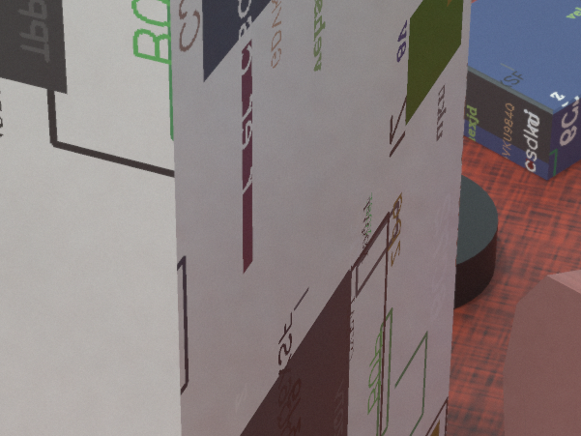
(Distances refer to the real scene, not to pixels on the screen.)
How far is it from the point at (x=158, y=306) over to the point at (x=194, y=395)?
Roughly 2.9 cm
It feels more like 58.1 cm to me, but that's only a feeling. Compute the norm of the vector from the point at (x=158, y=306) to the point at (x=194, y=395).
Roughly 2.9 cm
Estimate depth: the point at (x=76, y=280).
Roughly 50 cm
